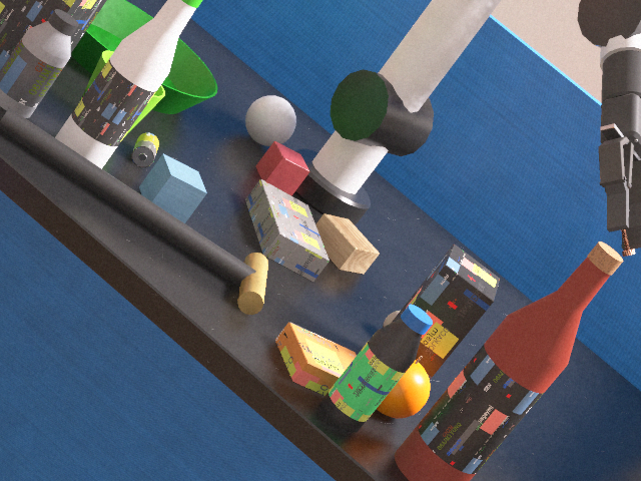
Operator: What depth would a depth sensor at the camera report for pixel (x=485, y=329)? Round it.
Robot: 8 feet
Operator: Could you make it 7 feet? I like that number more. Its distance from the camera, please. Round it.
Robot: 8 feet
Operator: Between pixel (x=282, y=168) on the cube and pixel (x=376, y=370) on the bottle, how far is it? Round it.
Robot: 2 feet
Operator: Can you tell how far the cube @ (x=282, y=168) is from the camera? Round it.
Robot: 7 feet
